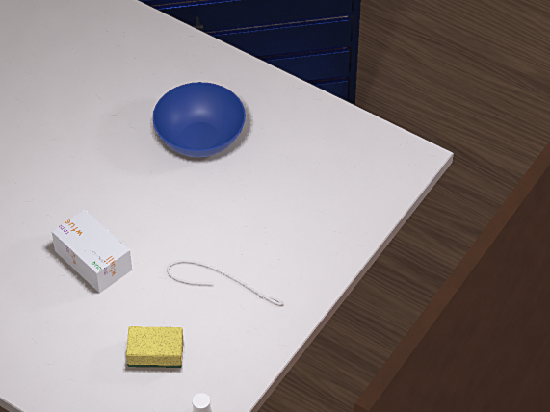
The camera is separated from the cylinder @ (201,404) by 2.64 m.
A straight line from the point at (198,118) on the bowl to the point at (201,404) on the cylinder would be 0.64 m long.
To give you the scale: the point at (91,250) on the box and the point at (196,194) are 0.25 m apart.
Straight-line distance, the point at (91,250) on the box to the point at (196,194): 0.25 m.
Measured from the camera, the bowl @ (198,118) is 3.07 m away.
